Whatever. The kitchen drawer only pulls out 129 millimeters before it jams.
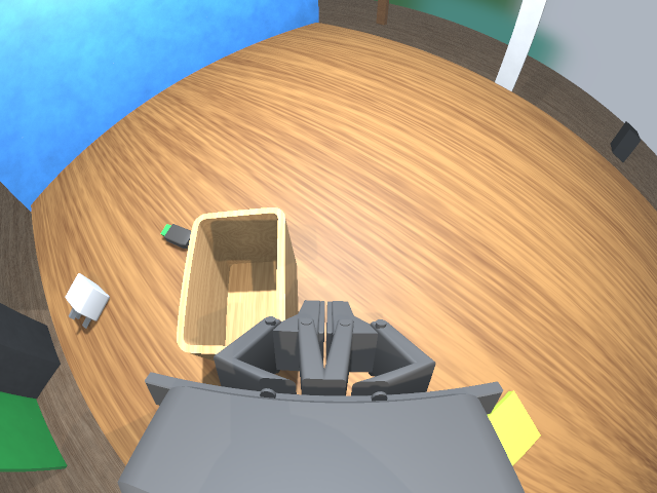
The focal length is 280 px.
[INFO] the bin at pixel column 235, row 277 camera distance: 273 millimeters.
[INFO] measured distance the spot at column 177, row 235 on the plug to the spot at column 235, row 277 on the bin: 93 millimeters.
